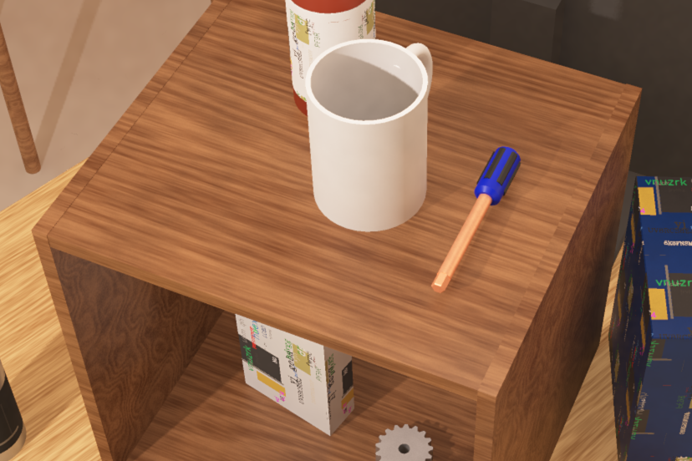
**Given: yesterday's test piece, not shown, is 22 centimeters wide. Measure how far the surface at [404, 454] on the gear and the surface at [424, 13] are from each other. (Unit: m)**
That's roughly 0.383 m.

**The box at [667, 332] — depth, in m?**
It's about 1.038 m away.

